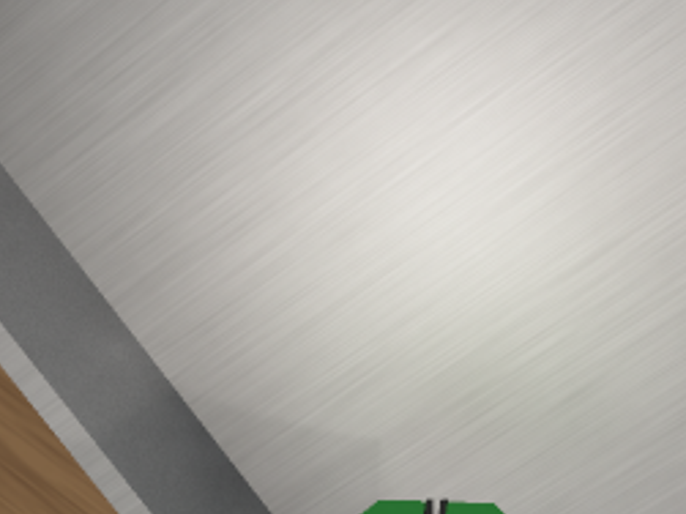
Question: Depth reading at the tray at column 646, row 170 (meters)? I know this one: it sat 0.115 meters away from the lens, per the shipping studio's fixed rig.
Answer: 0.115

